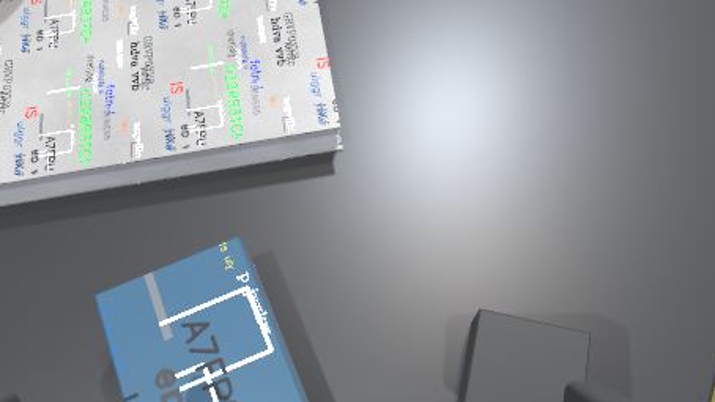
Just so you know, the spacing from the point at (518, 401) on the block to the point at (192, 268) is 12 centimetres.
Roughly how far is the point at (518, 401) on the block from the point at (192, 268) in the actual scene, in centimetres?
12 cm
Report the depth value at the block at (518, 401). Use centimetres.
20.7 cm
